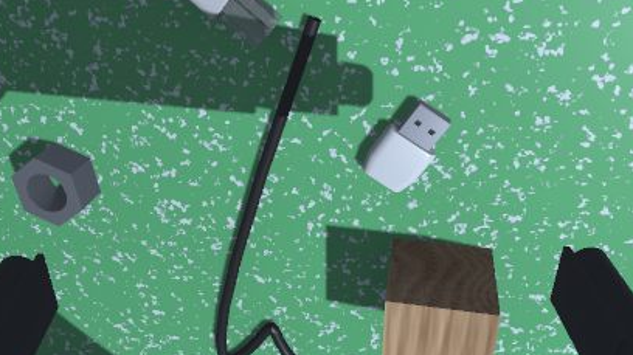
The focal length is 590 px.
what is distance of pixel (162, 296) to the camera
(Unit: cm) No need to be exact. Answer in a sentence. I'd say 25 centimeters.
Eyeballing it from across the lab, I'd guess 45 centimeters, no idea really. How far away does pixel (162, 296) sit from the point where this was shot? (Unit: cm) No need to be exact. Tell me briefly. 25 centimeters, roughly.
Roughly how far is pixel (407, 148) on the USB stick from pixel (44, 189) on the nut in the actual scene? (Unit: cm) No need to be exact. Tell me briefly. Roughly 14 centimeters in a straight line.
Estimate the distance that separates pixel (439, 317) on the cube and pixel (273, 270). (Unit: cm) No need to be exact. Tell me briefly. Roughly 7 centimeters in a straight line.
